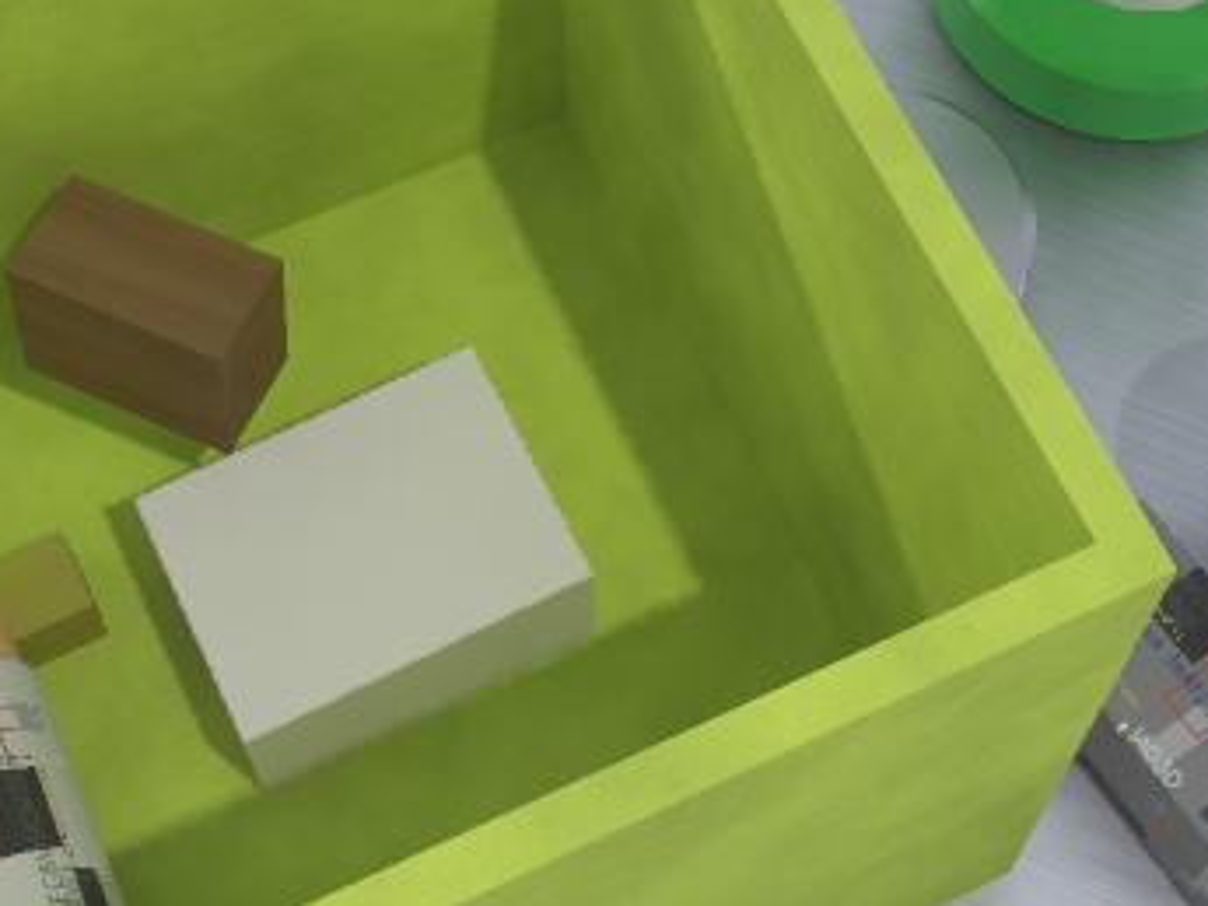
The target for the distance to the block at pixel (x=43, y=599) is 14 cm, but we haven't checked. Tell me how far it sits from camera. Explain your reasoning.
Real span ≈ 2.2 cm
Opposite edges: (7, 617), (86, 580)
Span in the image = √((86 − 7)² + (617 − 580)²) = 87 px
Focal length ≈ 2520 px
Depth = focal length × real span / span in the image = 2520 × 2.2 / 87 = 63.7 cm
